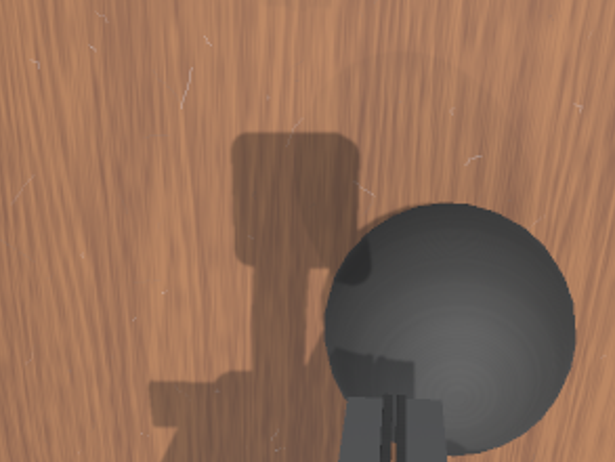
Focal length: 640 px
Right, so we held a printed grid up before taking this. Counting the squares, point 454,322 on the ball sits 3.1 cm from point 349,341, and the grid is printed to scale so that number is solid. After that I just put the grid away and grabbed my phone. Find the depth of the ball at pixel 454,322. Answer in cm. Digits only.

15.7

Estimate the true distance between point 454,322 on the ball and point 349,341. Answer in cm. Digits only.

3.1

